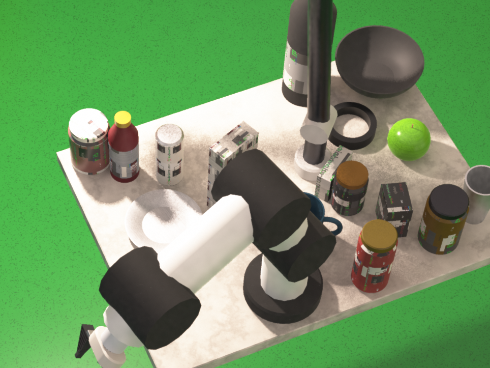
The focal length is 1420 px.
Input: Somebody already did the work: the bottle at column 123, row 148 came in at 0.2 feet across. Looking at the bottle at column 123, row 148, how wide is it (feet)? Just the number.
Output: 0.2
